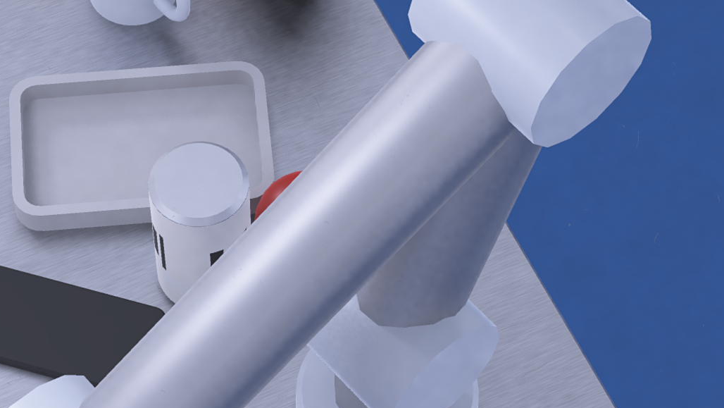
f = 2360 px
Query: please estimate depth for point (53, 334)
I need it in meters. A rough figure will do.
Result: Point (53, 334) sits about 1.6 m away.
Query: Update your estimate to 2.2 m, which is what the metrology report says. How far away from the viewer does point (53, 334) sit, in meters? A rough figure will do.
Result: 2.2 m, going by the figure you gave.
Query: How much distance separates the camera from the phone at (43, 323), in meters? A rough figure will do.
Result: That's 2.2 m.
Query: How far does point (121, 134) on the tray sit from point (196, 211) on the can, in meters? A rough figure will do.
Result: I get 0.3 m.
